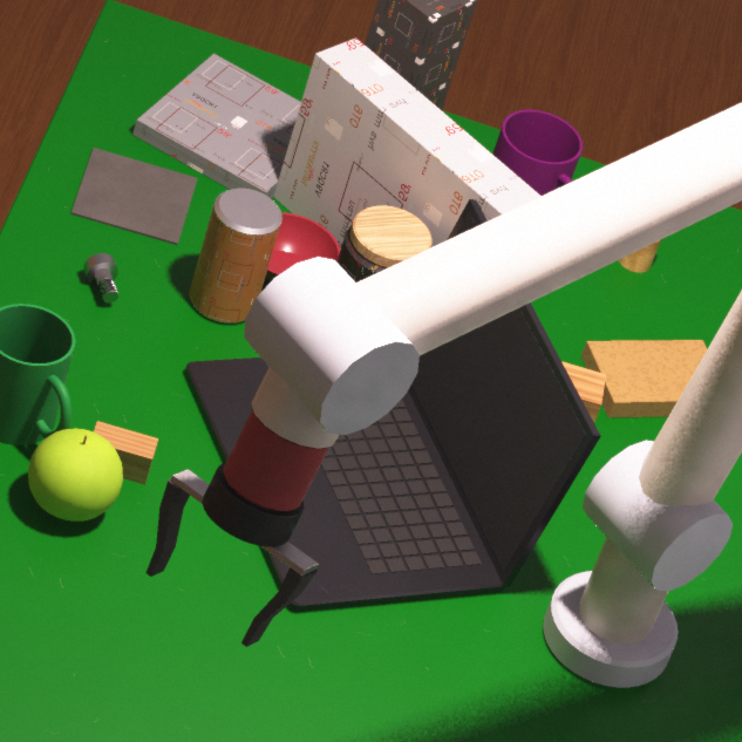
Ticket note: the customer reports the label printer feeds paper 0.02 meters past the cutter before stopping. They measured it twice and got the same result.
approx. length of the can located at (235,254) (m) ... 0.13
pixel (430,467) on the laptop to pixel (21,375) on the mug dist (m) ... 0.41
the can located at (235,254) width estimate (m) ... 0.06
